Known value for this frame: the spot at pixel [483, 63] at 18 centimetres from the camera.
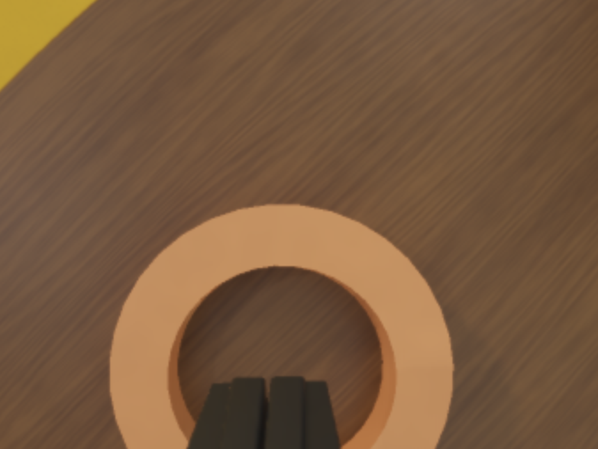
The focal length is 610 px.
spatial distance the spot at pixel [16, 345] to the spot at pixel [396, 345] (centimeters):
11
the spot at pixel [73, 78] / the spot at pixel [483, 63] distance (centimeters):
12.5
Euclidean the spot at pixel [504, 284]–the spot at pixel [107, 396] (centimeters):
12.2
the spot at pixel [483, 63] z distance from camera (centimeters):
18
